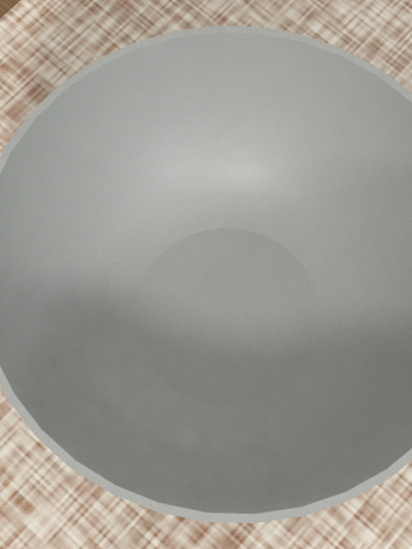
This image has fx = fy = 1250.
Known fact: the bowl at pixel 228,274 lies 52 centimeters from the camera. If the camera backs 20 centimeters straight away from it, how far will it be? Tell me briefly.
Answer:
That would be 72 centimeters.
